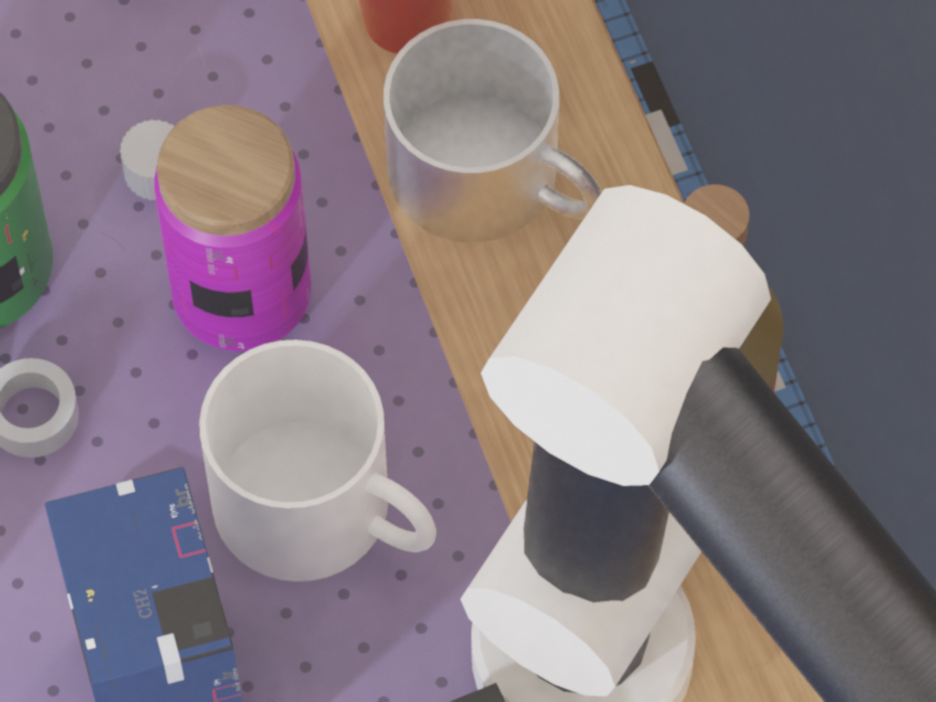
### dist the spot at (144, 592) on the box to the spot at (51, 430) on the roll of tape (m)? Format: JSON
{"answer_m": 0.22}

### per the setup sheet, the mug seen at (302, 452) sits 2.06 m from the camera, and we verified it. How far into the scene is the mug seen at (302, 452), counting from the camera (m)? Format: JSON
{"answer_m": 2.06}

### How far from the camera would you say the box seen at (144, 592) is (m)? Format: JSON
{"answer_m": 1.85}

